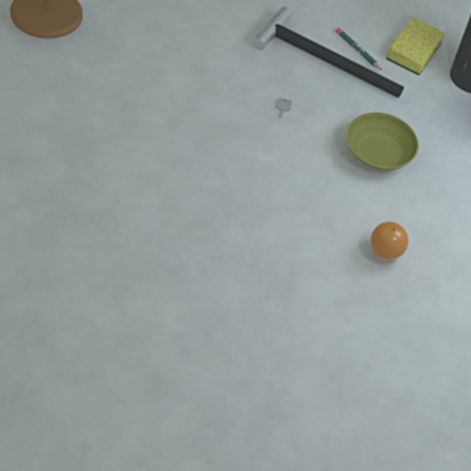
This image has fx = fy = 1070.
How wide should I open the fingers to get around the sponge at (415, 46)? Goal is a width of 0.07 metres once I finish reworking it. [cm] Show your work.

Distance ≈ 204.8 cm
Endpoints: (398, 34), (431, 56)
Size in pixels = √((431 - 398)² + (56 - 34)²) = 40 px
Physical size = distance × size in pixels / focal length = 204.8 × 40 / 1070 = 7.7 cm
